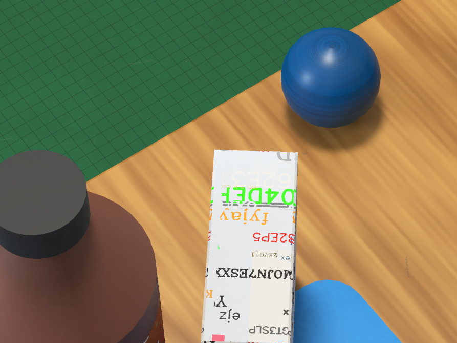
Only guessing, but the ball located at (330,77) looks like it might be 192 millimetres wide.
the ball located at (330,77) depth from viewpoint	685 millimetres
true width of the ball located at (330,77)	39 millimetres
